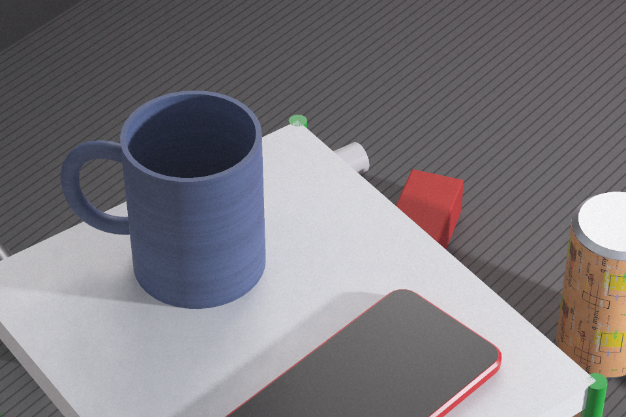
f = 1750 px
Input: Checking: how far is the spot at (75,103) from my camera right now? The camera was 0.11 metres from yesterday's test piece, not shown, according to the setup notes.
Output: Approximately 1.439 metres
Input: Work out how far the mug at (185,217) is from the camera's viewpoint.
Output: Approximately 0.897 metres
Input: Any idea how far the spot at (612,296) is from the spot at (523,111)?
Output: Approximately 0.308 metres
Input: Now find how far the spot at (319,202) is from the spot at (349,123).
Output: Approximately 0.42 metres
